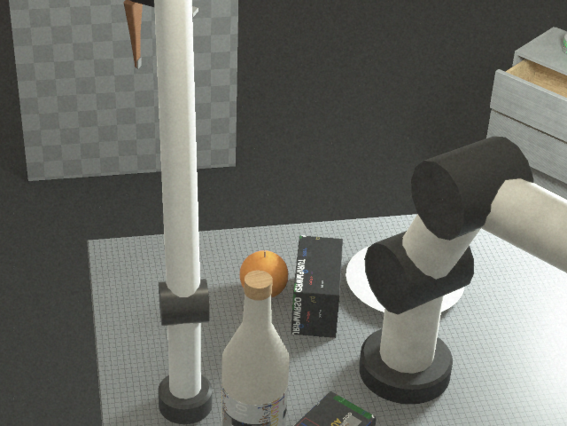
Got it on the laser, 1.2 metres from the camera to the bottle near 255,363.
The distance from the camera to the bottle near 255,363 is 1.2 metres.
